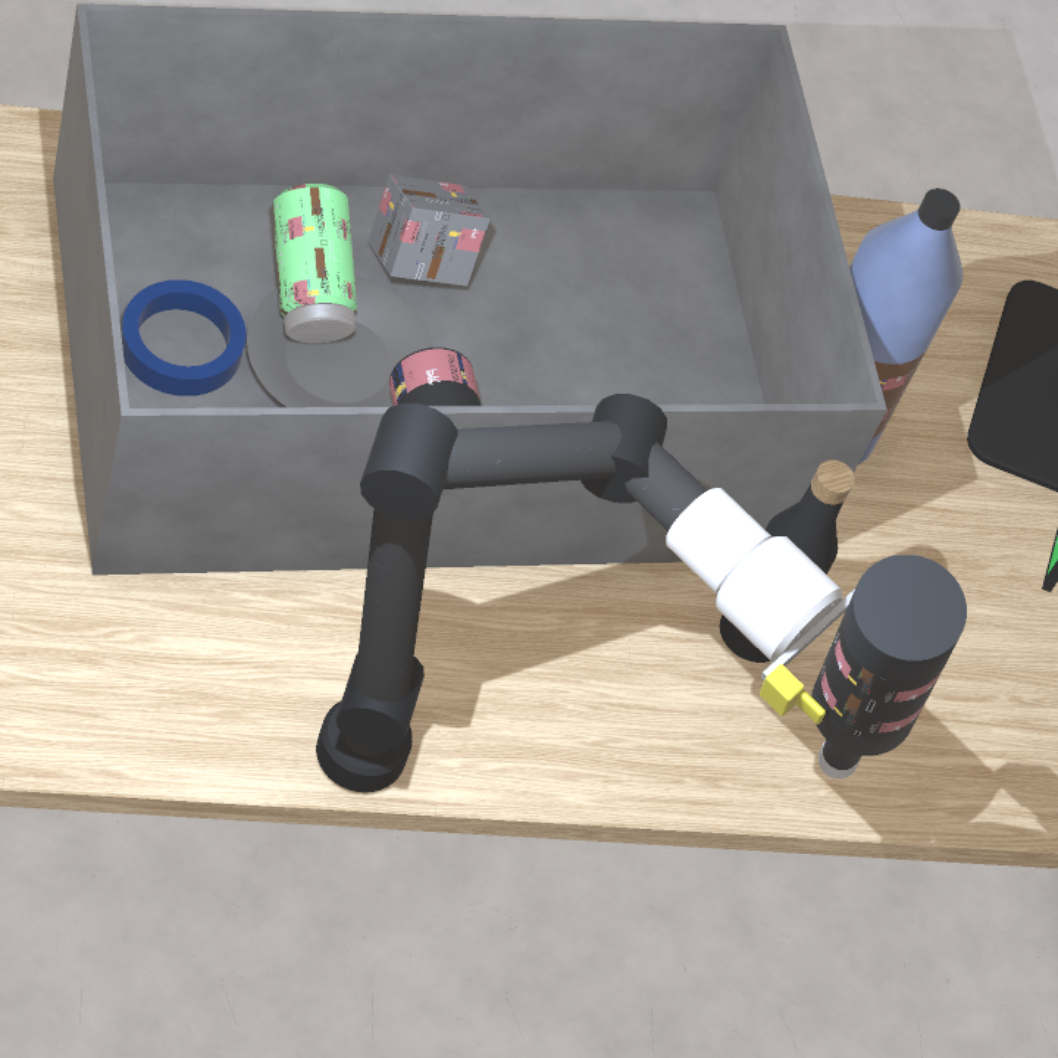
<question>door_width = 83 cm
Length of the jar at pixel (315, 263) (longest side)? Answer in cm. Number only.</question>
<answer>13</answer>
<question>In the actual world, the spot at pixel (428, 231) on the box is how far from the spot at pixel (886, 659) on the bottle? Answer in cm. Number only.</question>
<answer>74</answer>
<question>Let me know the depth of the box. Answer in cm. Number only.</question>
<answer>260</answer>
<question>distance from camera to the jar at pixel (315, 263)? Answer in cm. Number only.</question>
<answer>256</answer>
